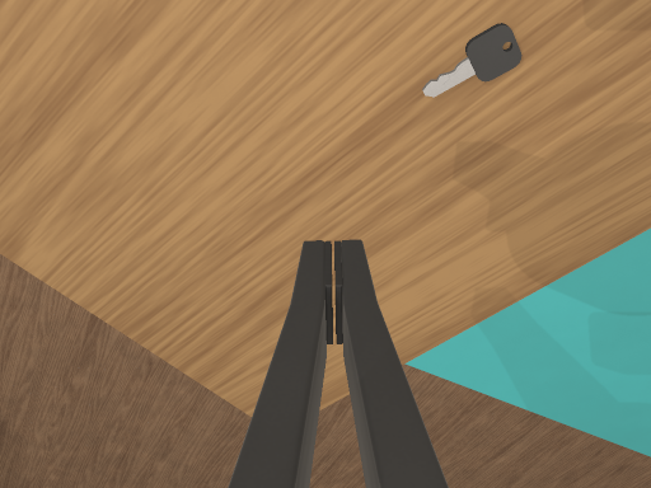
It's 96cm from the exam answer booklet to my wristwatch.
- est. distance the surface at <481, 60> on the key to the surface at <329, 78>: 6cm
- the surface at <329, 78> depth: 23cm
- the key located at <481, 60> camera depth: 22cm
